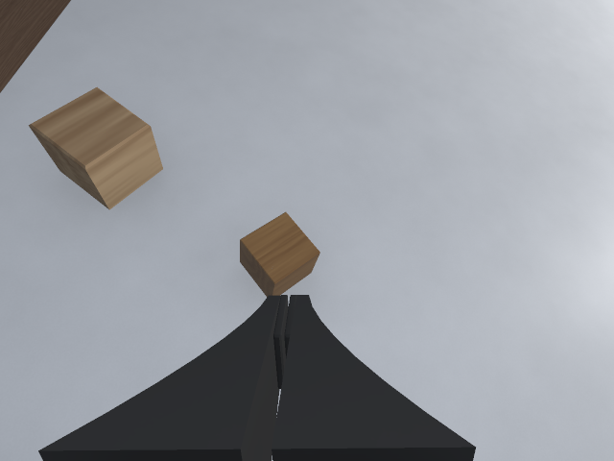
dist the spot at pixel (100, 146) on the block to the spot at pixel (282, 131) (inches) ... 5
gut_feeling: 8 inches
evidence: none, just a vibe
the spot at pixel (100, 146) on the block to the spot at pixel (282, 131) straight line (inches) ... 5
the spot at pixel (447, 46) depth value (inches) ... 13
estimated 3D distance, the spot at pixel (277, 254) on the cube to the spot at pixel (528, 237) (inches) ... 7
